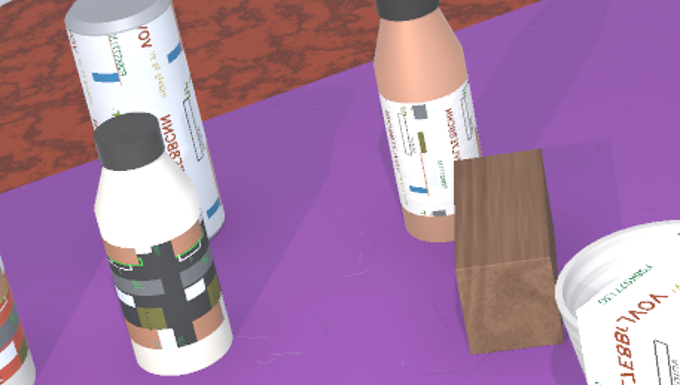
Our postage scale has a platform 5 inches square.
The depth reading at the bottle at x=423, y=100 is 40 inches.
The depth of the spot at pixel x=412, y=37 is 40 inches.
